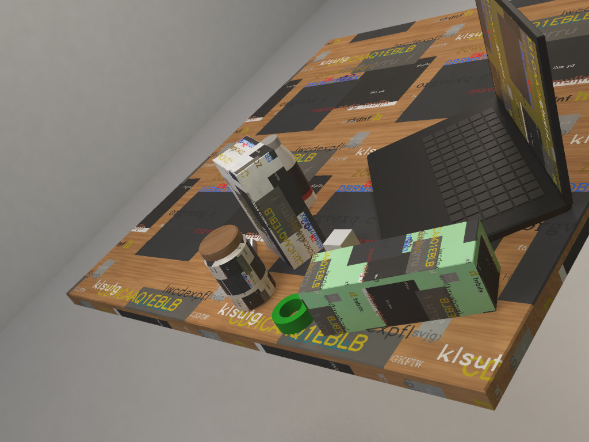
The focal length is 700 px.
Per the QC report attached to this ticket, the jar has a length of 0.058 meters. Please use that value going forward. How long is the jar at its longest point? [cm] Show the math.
Real span = 5.8 cm (given)
No estimate is needed, so the answer is 5.8 cm.
